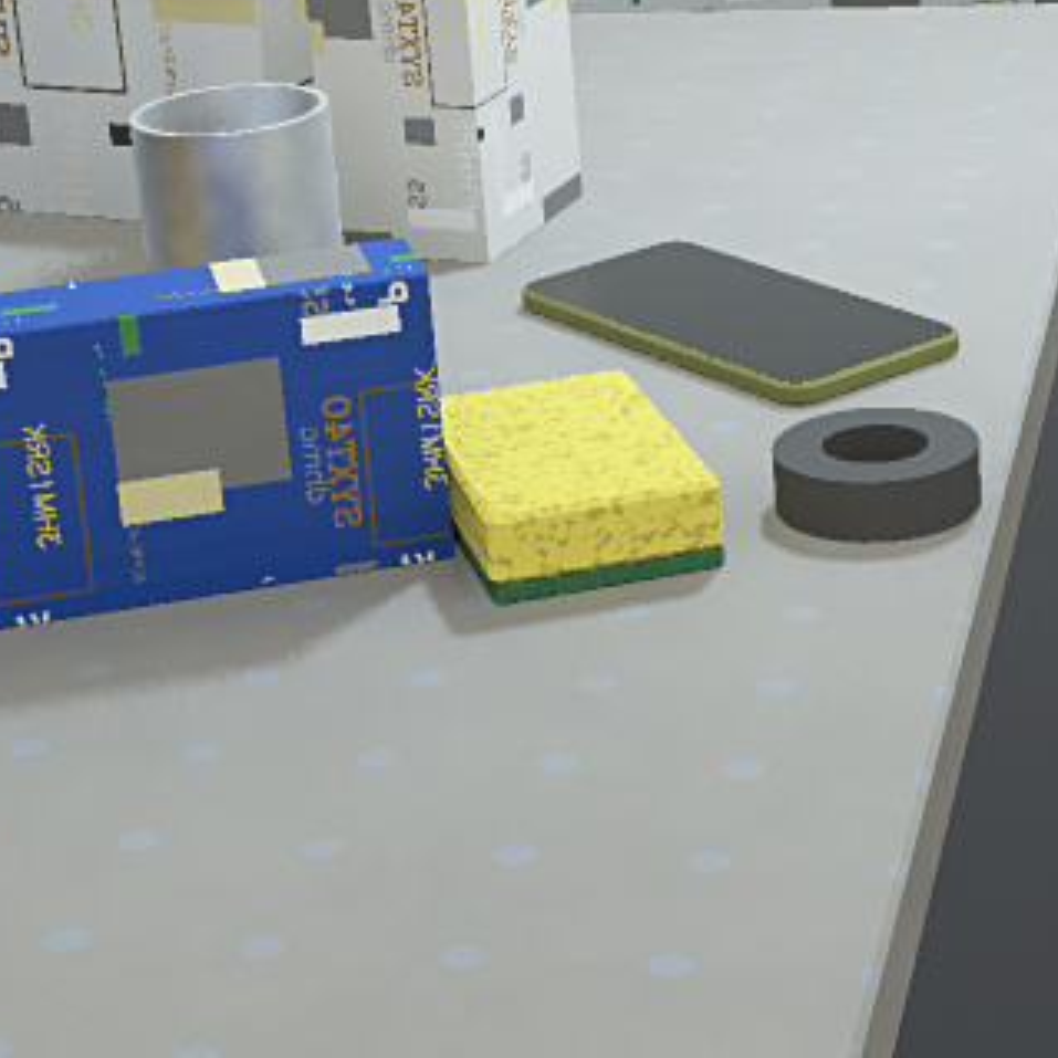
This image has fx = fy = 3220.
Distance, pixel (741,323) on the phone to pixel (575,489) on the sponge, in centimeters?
20 cm.
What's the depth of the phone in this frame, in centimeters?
110.9 cm.
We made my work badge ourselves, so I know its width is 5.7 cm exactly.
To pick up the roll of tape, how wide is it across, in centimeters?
6 cm.
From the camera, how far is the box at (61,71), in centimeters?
130.2 cm.
